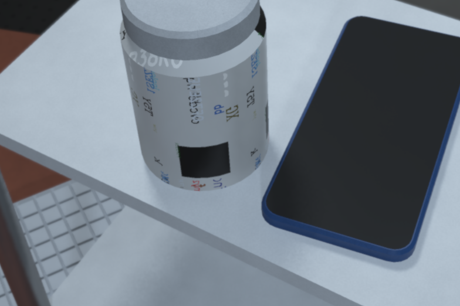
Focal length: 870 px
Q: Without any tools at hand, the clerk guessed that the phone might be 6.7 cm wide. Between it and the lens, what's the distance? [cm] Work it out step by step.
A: Physical size ~ 6.8 cm
Edges: (303, 112), (444, 155)
Size in pixels = sqrt((444 - 303)**2 + (155 - 112)**2) = 147 px
Distance from the camera = focal length * physical size / size in pixels = 870 * 6.8 / 147 = 40.2 cm
